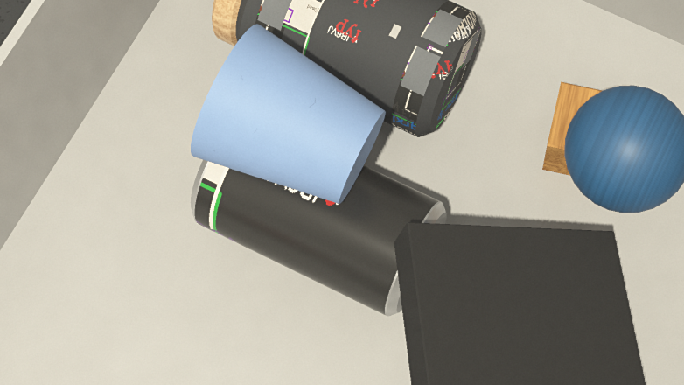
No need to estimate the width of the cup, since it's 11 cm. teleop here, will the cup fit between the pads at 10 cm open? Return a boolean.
False
